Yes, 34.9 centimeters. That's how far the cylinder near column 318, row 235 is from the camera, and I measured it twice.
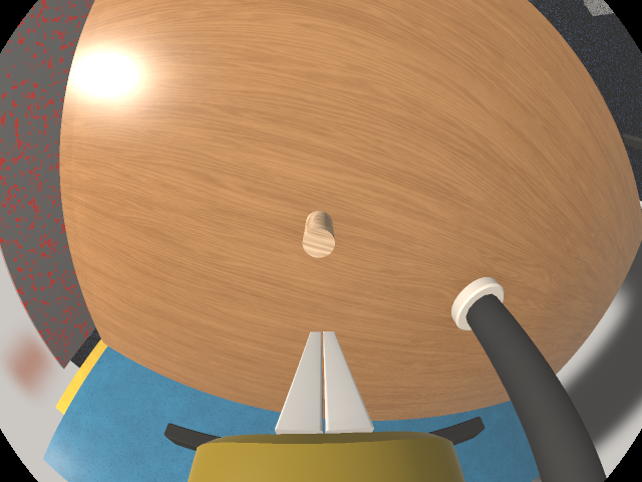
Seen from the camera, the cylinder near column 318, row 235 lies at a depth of 34.9 centimeters.
